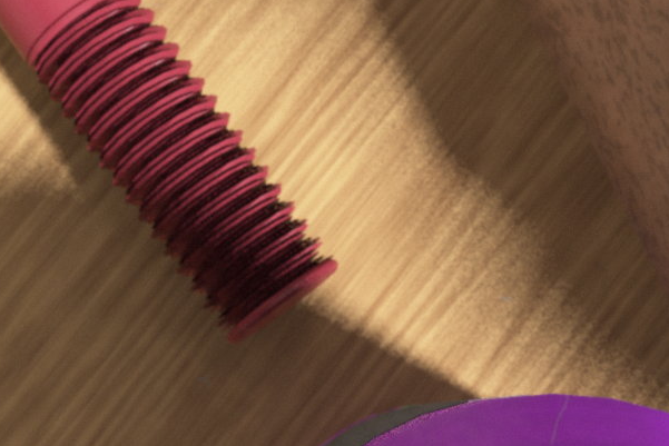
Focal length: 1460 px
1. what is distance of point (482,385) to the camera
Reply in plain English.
Measured from the camera, point (482,385) is 0.222 metres away.
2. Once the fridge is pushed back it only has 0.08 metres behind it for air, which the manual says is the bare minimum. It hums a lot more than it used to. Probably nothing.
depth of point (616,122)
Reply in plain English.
Measured from the camera, point (616,122) is 0.21 metres away.
